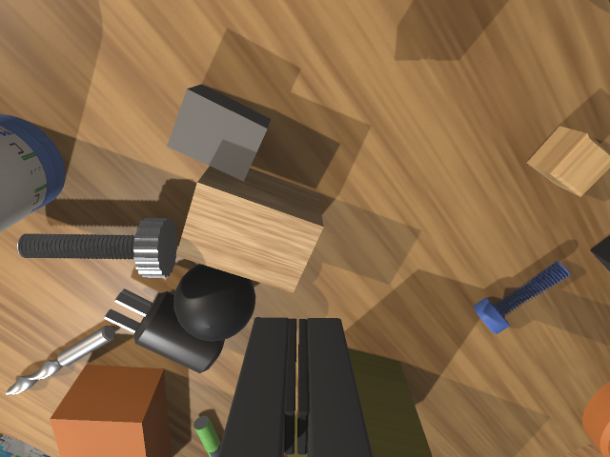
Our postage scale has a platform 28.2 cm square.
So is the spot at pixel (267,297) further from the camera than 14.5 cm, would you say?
yes
